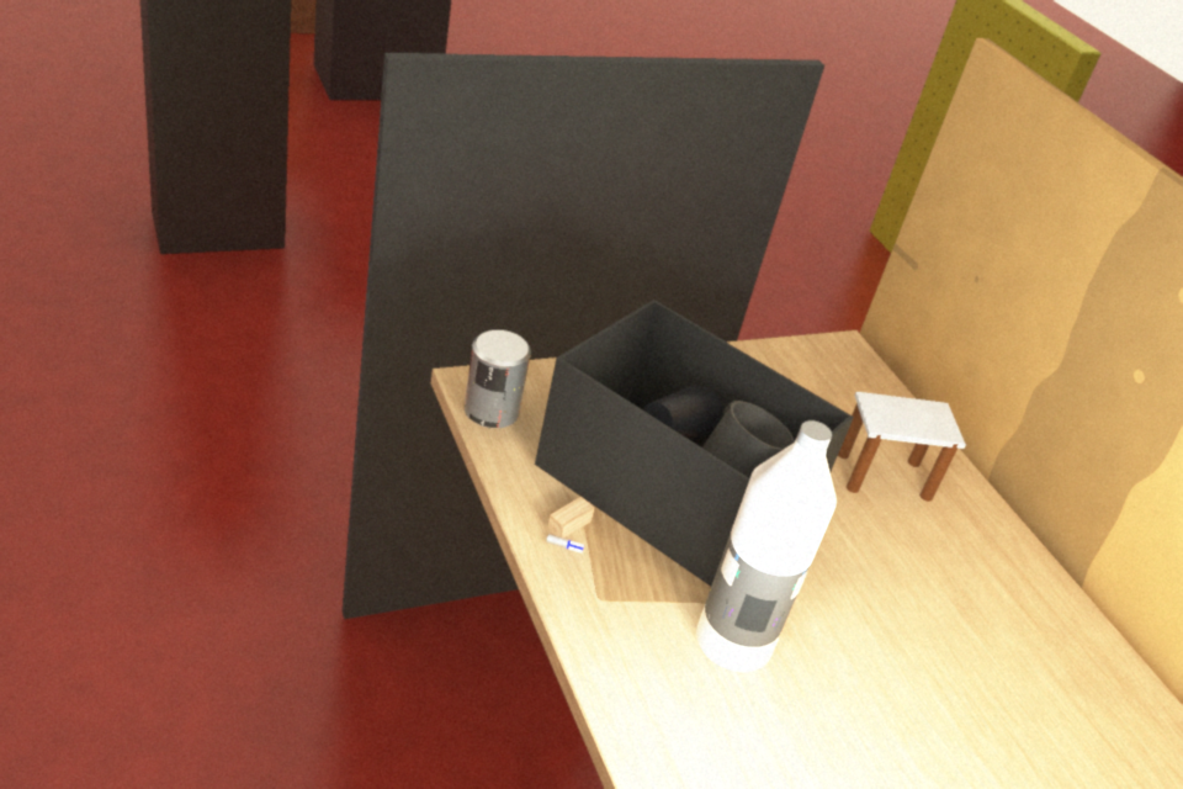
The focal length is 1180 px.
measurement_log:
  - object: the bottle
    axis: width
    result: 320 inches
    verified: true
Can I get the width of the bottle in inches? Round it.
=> About 3 inches, going by the photo. Is 320 inches a typo?
